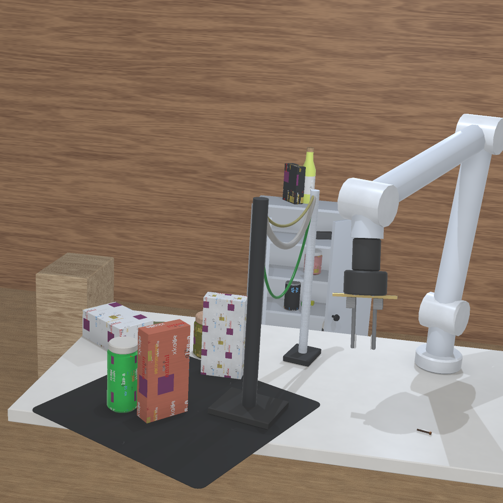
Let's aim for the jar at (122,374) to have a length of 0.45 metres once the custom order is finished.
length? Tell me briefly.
The true length of the jar at (122,374), not its pixel size, is 0.15 metres.
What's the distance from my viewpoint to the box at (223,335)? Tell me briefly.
Along the camera's viewing axis, the box at (223,335) is 1.64 metres out.
